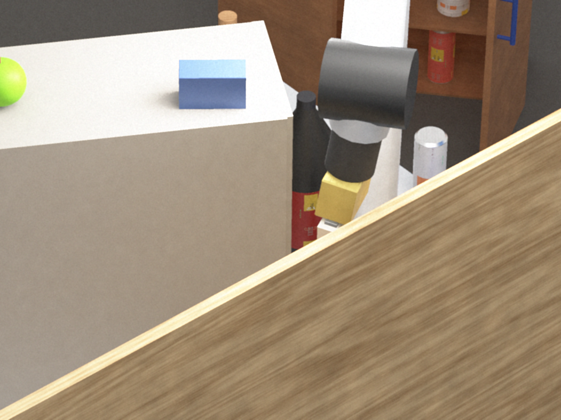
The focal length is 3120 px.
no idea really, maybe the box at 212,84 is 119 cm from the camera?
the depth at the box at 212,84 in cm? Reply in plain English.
I'd estimate 438 cm.

